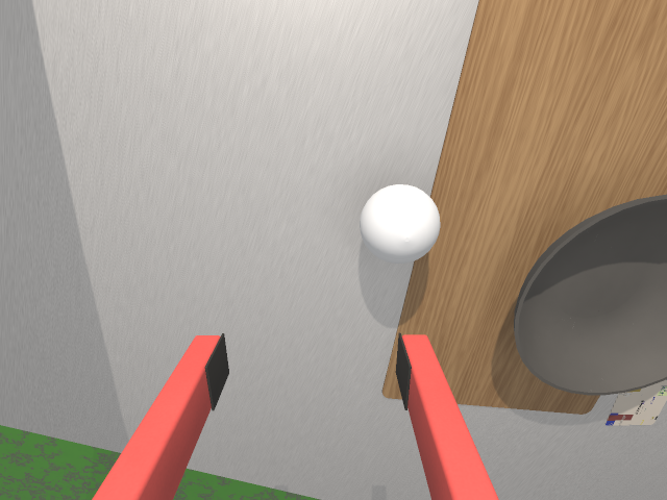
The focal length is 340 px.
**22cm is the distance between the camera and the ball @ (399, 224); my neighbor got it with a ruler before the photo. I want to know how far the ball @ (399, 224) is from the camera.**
22cm

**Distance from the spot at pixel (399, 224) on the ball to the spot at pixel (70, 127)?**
approximately 24.4cm

